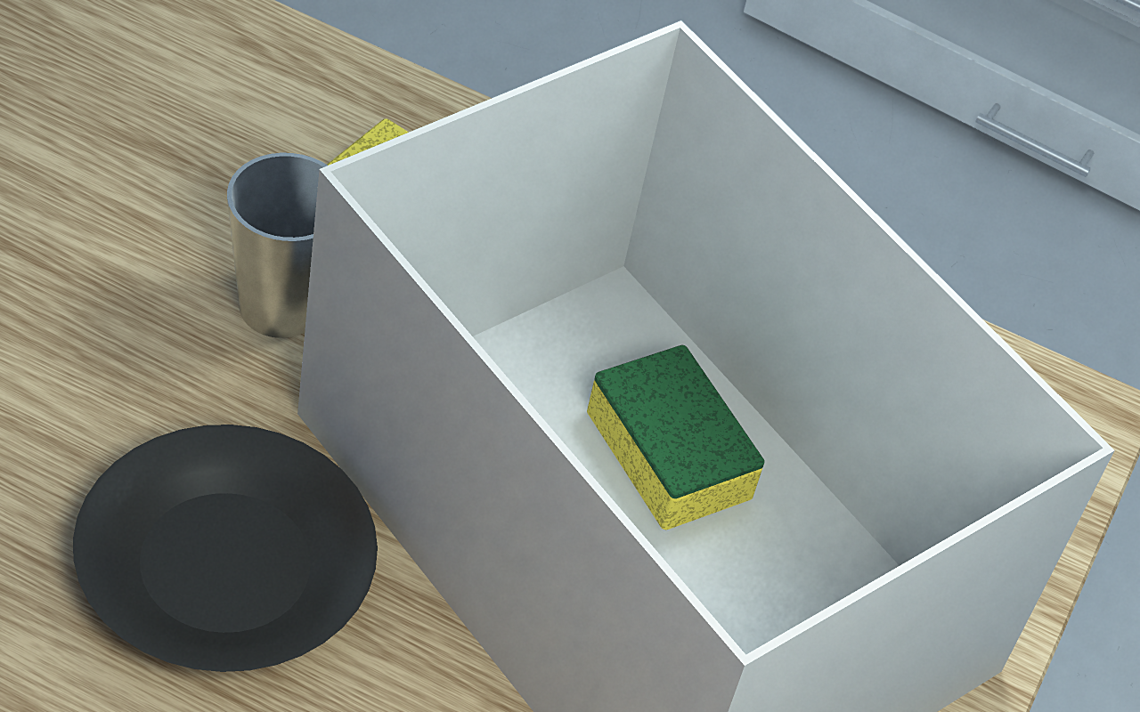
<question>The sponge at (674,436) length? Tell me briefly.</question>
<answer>The true length of the sponge at (674,436), not its pixel size, is 0.11 meters.</answer>
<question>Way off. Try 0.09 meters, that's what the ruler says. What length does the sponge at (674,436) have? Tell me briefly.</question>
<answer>The span of the sponge at (674,436) along its longest direction is 0.09 meters.</answer>
